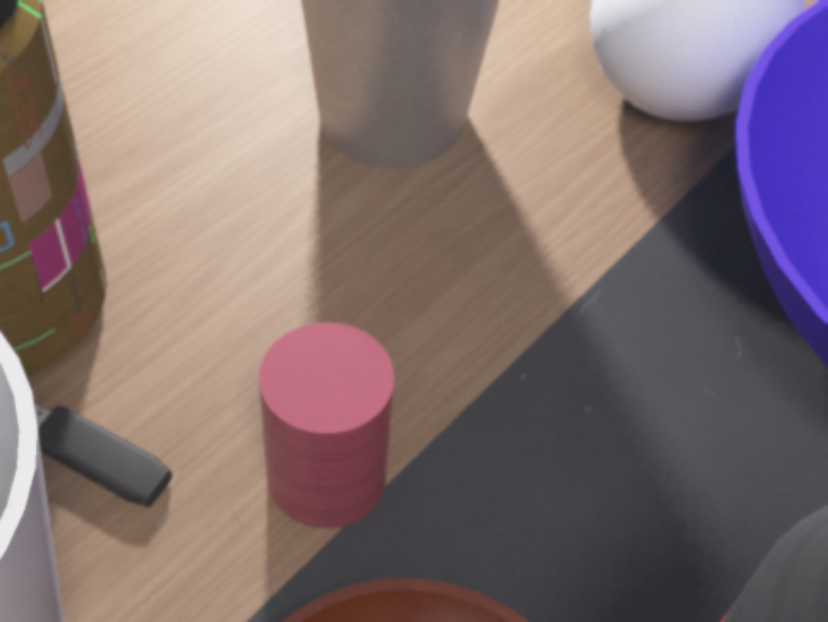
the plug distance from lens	32.9 cm
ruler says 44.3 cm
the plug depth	44.3 cm
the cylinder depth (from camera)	38.4 cm
